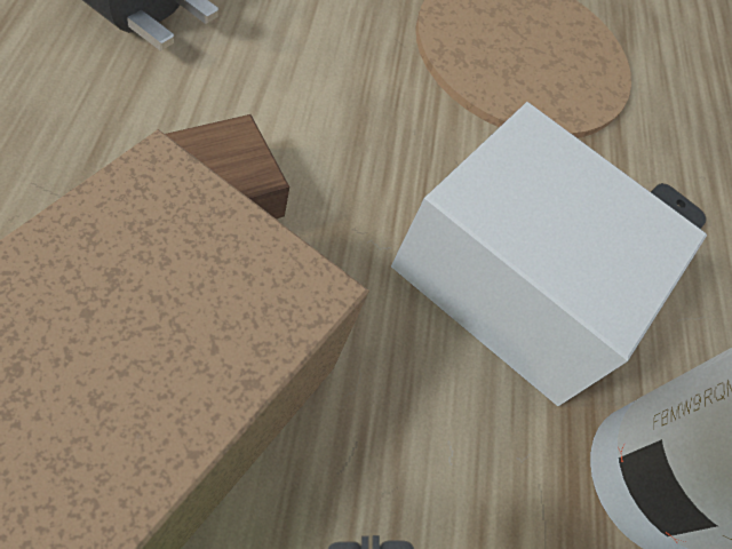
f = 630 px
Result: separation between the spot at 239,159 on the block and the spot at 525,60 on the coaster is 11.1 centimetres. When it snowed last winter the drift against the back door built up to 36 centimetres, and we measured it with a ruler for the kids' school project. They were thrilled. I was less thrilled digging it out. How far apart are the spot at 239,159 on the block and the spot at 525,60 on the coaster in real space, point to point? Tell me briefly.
I get 11.1 centimetres.

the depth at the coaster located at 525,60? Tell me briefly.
It's 21.1 centimetres away.

